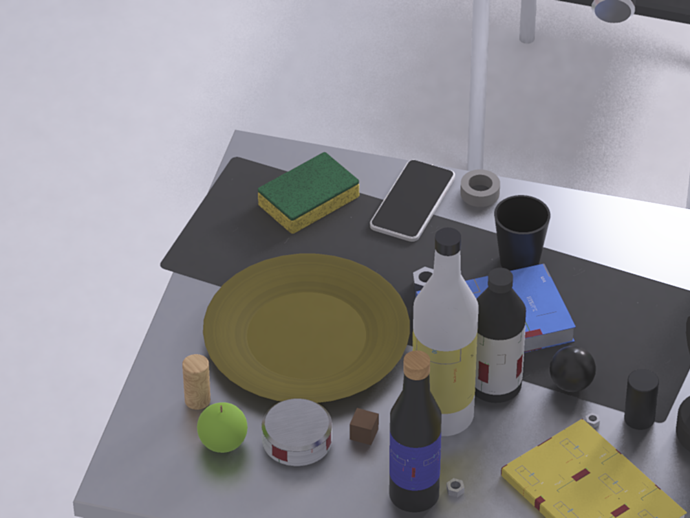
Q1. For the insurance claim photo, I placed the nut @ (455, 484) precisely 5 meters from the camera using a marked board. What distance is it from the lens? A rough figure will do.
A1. 5 meters

